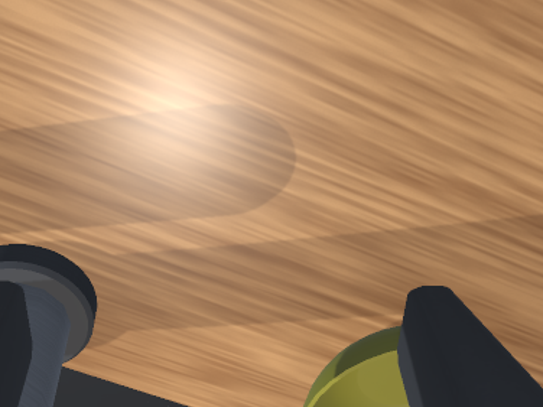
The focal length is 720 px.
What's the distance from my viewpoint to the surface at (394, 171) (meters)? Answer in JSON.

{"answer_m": 0.418}

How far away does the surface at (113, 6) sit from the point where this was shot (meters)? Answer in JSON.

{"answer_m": 0.351}

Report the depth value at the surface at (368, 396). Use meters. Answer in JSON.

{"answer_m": 0.515}

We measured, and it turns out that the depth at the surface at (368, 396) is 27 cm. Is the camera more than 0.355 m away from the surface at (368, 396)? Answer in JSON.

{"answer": false}

